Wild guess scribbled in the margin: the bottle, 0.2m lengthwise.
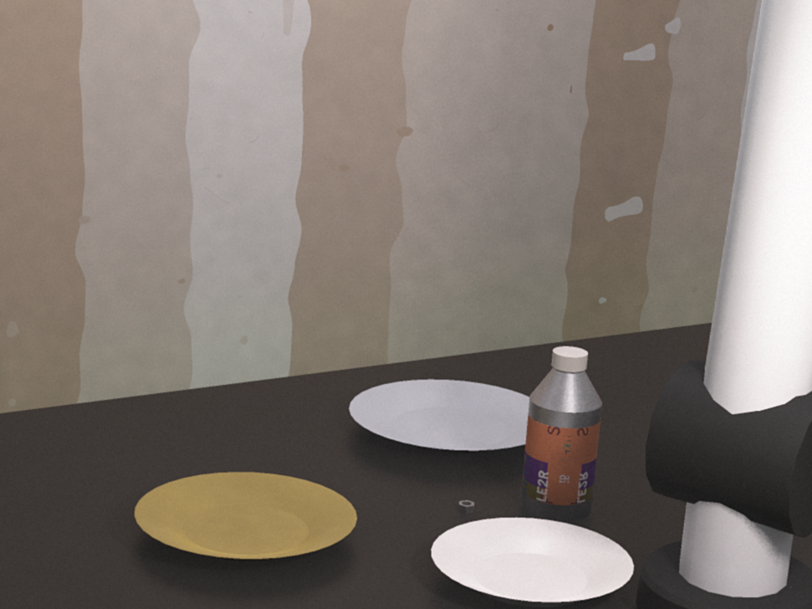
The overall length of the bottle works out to 0.15m.
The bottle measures 0.06m across.
